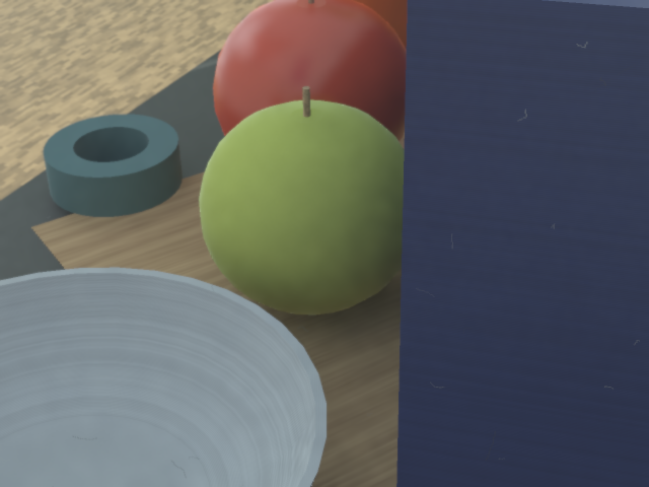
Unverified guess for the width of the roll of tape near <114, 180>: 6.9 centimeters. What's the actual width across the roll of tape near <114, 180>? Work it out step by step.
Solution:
Depth ≈ 46.5 cm
Endpoints: (47, 175), (179, 156)
Apparent span = √((179 - 47)² + (175 - 156)²) = 133 px
Focal length ≈ 1110 px
Physical span = depth · apparent span / focal length = 46.5 · 133 / 1110 = 5.6 cm
